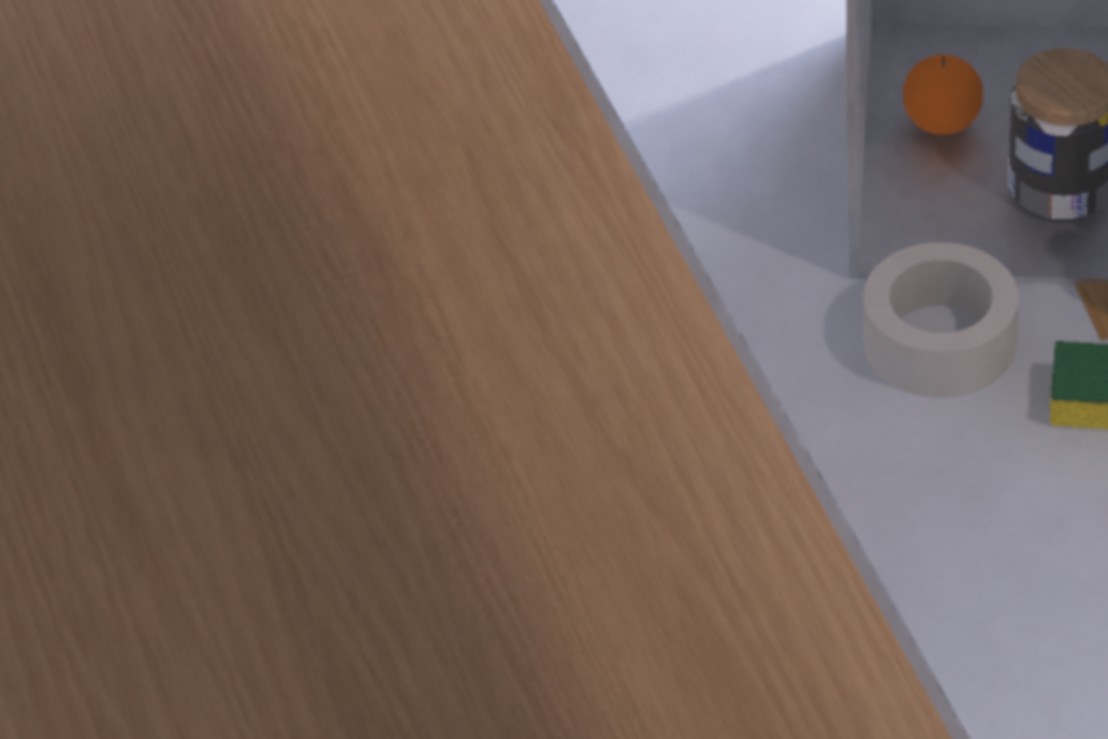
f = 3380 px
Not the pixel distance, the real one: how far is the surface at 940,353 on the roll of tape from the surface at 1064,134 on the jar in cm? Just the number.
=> 21
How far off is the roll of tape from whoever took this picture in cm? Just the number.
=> 243
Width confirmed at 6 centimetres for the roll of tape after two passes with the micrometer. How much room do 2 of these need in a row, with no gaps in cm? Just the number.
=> 12
